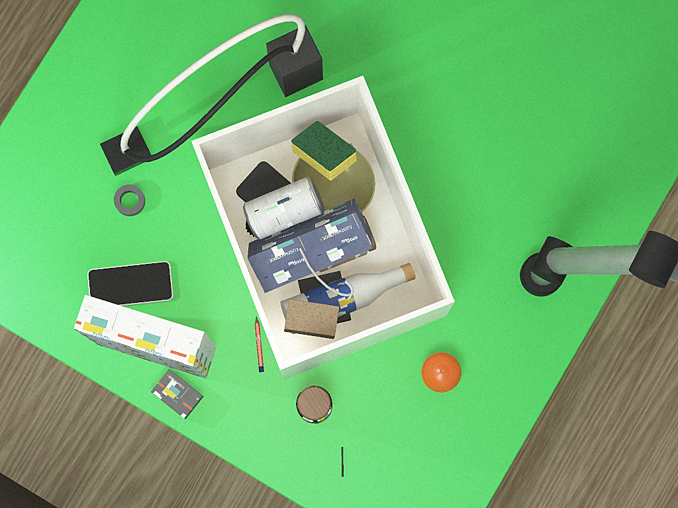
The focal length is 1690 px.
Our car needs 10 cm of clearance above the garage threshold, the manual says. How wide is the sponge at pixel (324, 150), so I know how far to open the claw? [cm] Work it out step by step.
Distance from the camera ~ 281.9 cm
Opposite edges: (312, 165), (336, 134)
Size in the image = sqrt((336 - 312)**2 + (165 - 134)**2) = 39 px
Real size = distance from the camera * size in the image / focal length = 281.9 * 39 / 1690 = 6.5 cm
